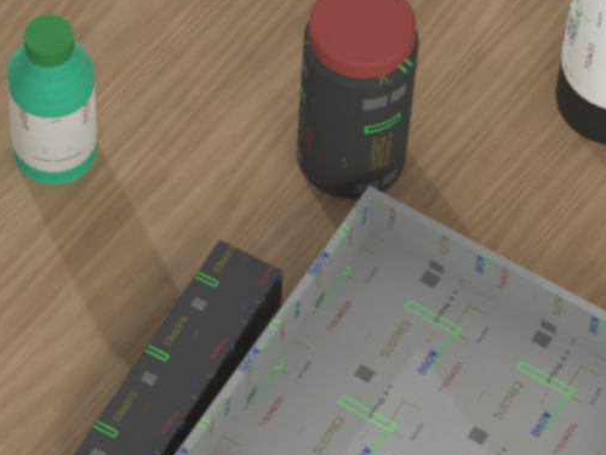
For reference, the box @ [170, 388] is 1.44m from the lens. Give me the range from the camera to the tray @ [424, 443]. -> 1.46m
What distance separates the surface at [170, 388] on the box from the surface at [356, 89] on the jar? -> 0.16m
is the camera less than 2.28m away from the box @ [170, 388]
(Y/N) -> Y
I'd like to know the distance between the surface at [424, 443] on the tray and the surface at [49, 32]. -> 0.26m
